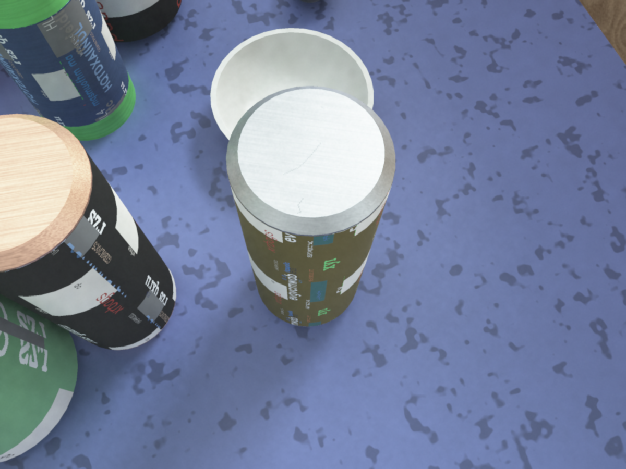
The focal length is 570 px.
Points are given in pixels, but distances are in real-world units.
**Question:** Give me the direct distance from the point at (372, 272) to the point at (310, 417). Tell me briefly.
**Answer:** Straight line: 8 centimetres.

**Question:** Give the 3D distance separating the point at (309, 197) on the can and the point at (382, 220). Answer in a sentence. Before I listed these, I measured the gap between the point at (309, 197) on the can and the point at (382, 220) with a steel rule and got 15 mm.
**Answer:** It looks closer to 14.9 centimetres, so I'd double-check that 15 mm.

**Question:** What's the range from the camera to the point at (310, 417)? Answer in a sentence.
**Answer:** I'd say 27.2 centimetres.

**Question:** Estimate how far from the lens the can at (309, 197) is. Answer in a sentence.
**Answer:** Its depth is about 16.7 centimetres.

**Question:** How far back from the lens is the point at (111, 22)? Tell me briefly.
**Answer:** 32.8 centimetres or so.

